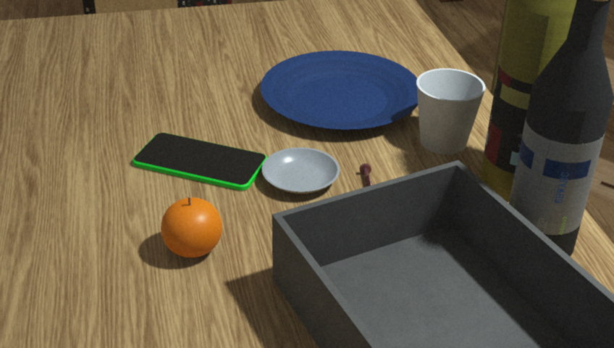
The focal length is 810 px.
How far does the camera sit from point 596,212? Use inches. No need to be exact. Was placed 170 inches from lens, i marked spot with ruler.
170 inches.
